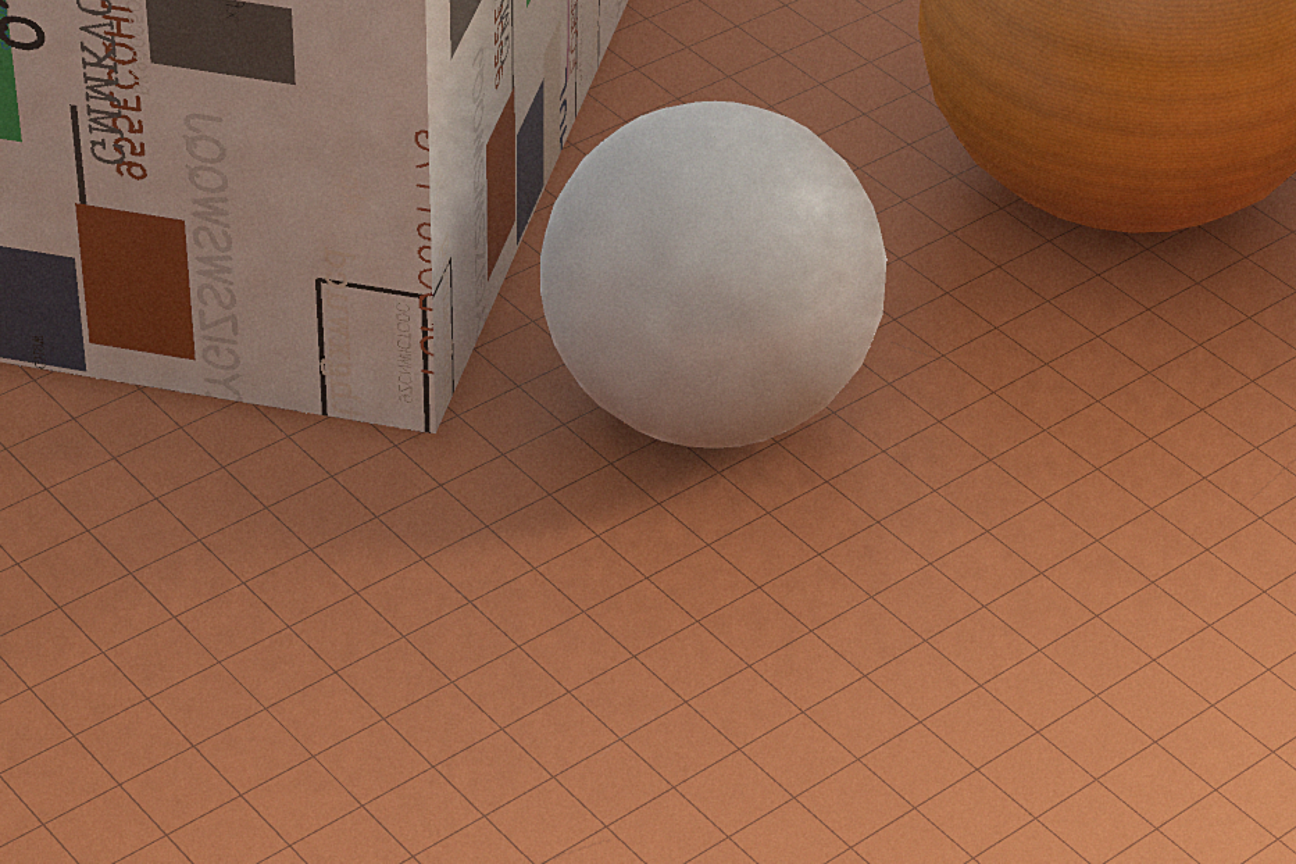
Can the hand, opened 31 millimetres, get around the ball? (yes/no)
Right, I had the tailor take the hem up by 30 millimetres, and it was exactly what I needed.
No.

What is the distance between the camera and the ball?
Approximately 393 millimetres.

